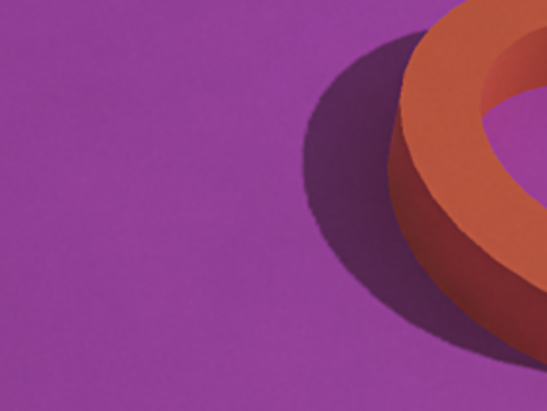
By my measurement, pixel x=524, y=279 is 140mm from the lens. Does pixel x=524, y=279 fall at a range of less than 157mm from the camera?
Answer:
Yes.
